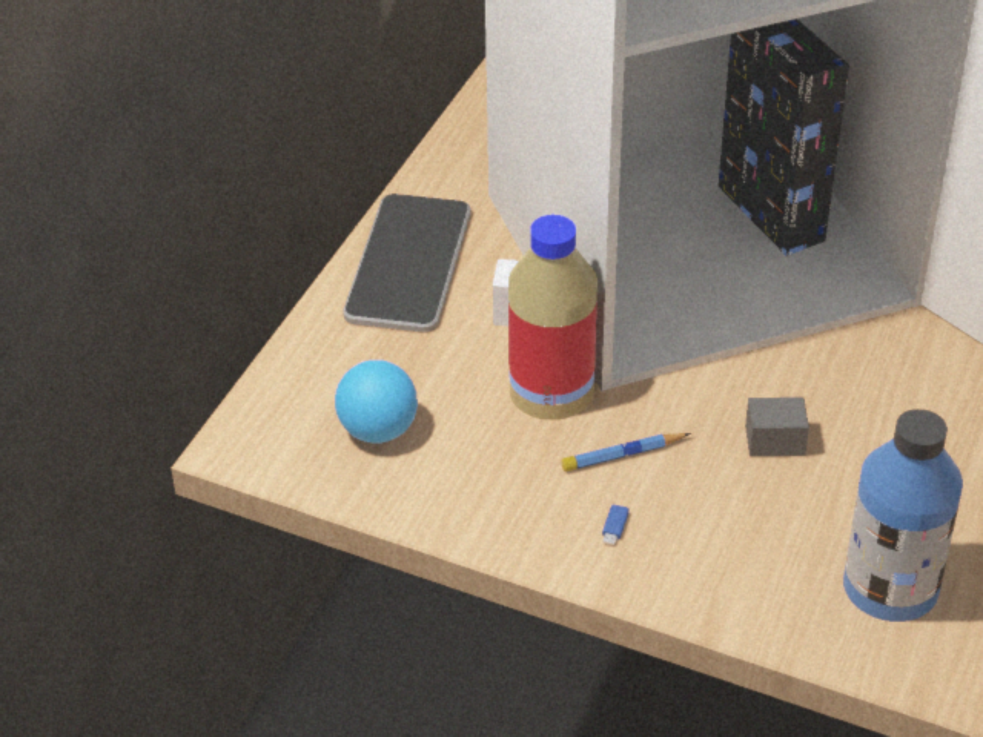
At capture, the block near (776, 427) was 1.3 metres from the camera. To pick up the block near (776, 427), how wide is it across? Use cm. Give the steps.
Depth = 130.0 cm (your figure)
Edges: (745, 427), (808, 427)
Size in the image = 808 − 745 = 63 px
Focal length ≈ 2000 px
Physical size = depth × size in the image / focal length = 130.0 × 63 / 2000 = 4.1 cm
